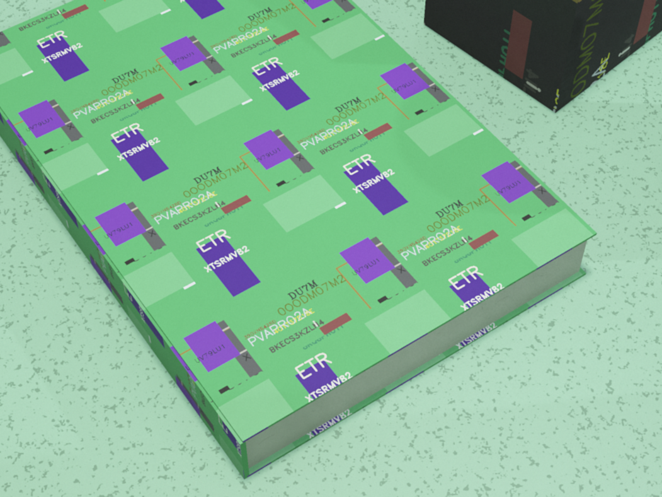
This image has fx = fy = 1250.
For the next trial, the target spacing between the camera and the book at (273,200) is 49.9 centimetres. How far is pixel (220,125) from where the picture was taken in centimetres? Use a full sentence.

The depth of pixel (220,125) is 45.9 centimetres.

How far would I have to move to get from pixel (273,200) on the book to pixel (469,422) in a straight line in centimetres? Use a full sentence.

The 3D distance between pixel (273,200) on the book and pixel (469,422) comes to 10.2 centimetres.

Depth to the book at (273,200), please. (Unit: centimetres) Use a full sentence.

The z-distance from the camera to the book at (273,200) is 43.7 centimetres.

